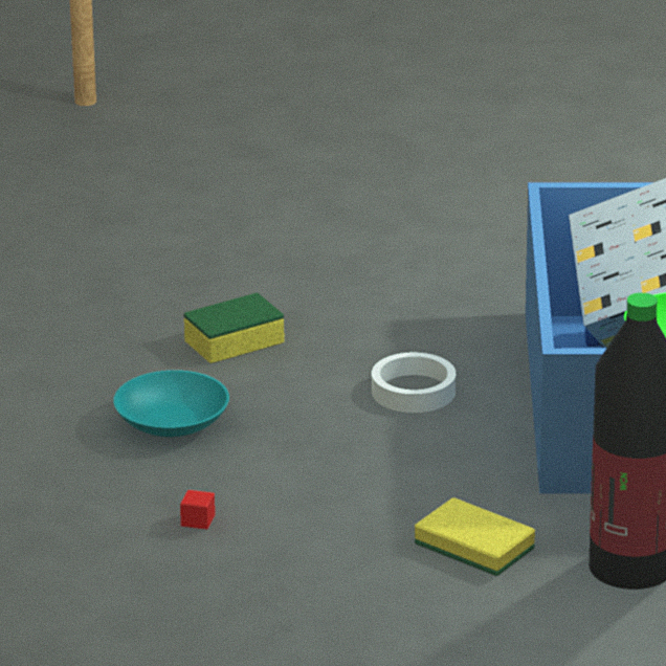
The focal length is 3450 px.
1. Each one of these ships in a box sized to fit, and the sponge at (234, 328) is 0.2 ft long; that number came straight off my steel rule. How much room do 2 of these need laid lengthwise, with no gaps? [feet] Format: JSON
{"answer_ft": 0.4}
